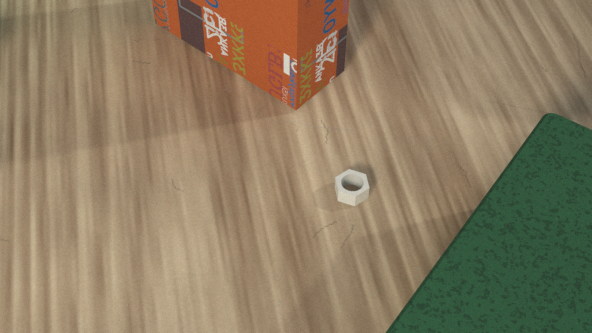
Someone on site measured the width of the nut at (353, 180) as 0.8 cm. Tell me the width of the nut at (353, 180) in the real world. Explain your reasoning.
True size = 0.8 cm (as stated)
Answer: 0.8 cm
